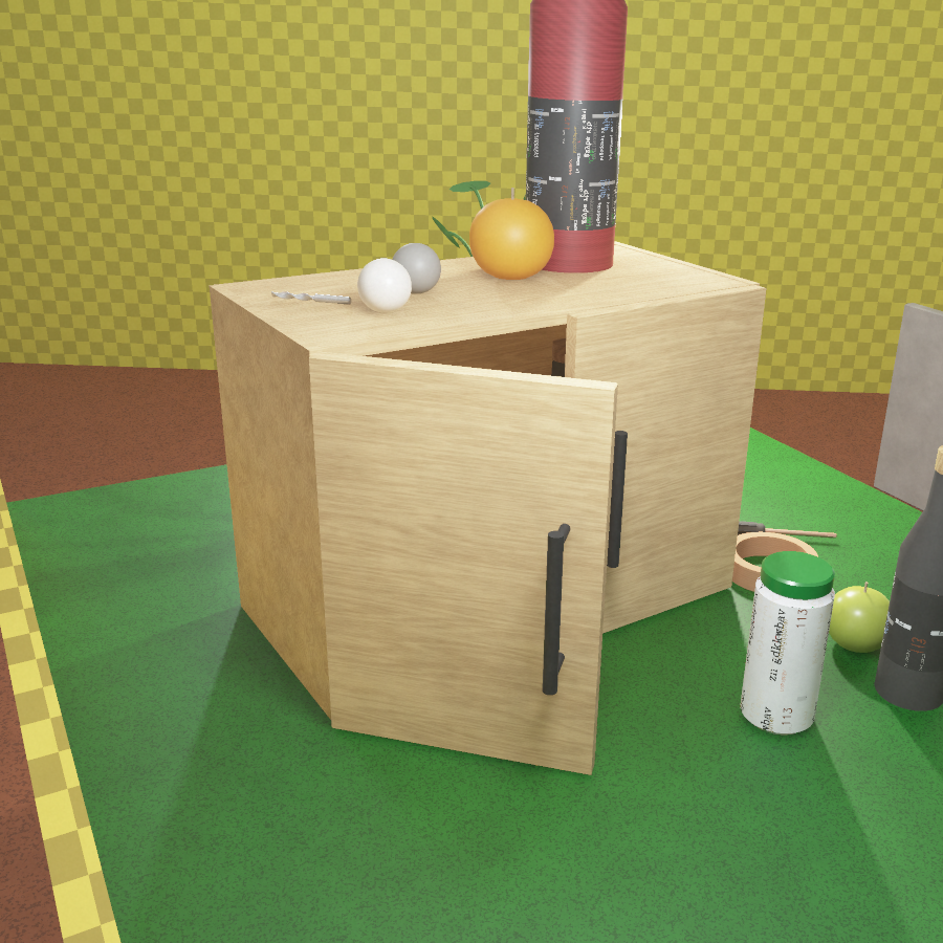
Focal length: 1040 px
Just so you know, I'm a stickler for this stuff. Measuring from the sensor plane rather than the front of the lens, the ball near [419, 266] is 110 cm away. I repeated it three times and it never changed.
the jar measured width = 7.6 cm
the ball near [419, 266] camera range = 110 cm
